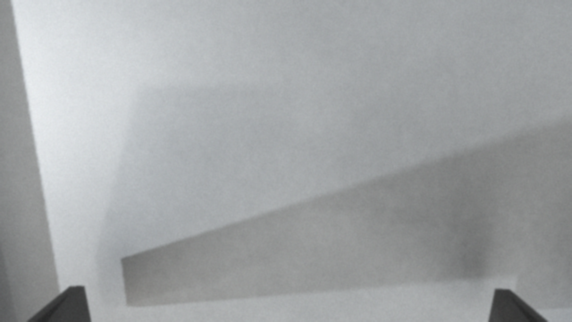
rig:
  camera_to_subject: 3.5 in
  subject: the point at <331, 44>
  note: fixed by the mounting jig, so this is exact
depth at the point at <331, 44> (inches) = 3.5
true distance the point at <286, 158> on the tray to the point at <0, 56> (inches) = 2.3
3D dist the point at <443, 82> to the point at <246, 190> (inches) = 1.8
